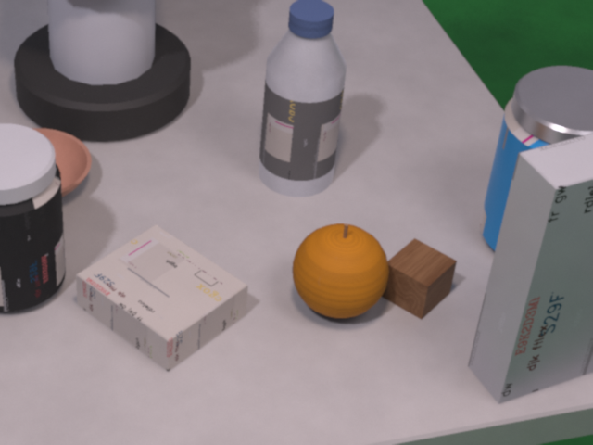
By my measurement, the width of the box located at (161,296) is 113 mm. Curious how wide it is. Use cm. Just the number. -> 11.3
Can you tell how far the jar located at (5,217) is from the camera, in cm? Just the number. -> 98.3
